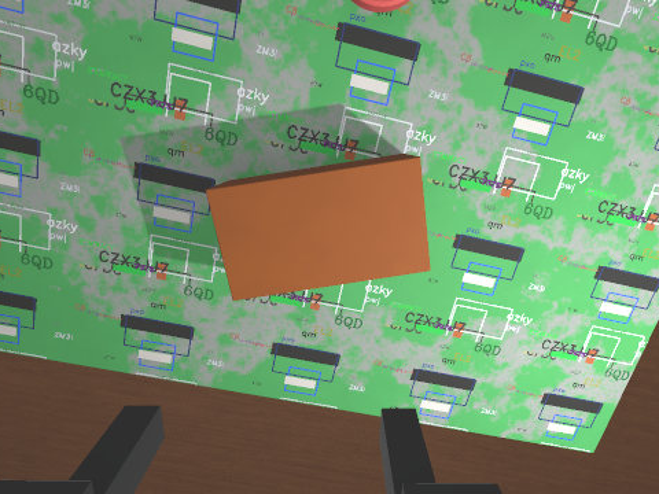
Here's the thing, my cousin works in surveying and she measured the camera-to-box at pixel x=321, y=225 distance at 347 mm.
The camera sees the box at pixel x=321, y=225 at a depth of 347 mm.
